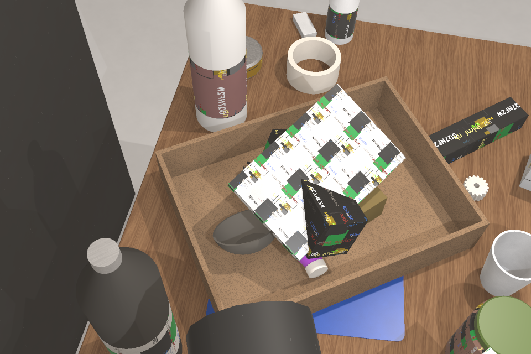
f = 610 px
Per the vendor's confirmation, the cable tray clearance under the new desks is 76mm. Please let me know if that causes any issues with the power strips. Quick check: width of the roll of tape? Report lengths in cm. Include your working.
Depth ~ 106.0 cm
Edge pixels: (287, 63), (339, 67)
Apparent size = sqrt((339 - 287)**2 + (67 - 63)**2) = 52 px
Real size = depth * apparent size / focal length = 106.0 * 52 / 610 = 9.0 cm
